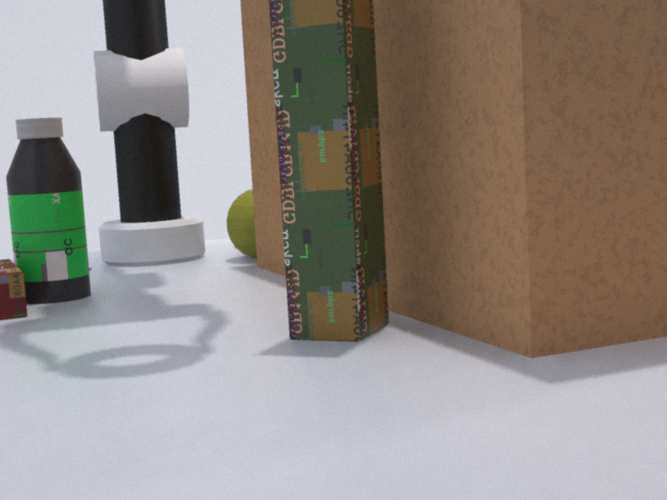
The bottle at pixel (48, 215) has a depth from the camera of 0.66 m.
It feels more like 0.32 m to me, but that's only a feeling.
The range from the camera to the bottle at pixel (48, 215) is 0.66 m.
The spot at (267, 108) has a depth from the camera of 0.73 m.
